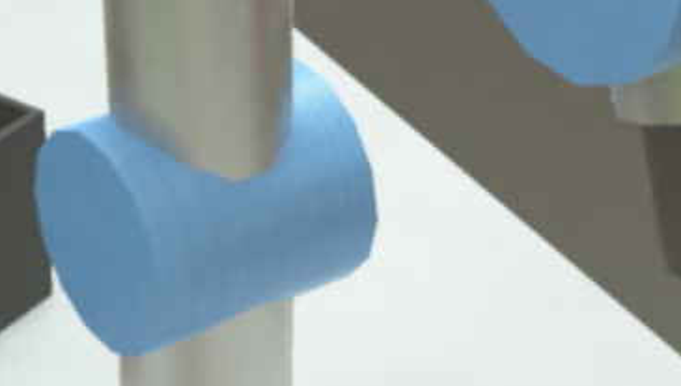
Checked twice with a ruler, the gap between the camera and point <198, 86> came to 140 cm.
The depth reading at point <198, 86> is 140 cm.
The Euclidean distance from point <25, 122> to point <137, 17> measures 40 cm.
